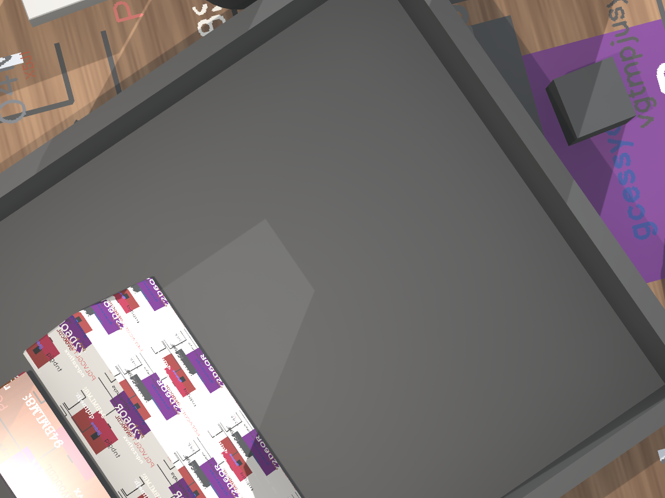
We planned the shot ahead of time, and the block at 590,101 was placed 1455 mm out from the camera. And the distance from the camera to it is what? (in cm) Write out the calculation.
Distance = 145.5 cm (from the question)
Answer: 145.5 cm
